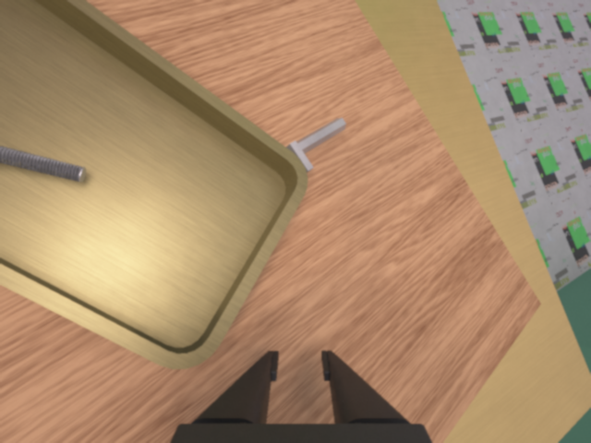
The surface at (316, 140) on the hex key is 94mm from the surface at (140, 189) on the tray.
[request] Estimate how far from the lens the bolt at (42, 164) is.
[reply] 126mm
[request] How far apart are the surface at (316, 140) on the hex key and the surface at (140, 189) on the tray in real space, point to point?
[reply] 94mm
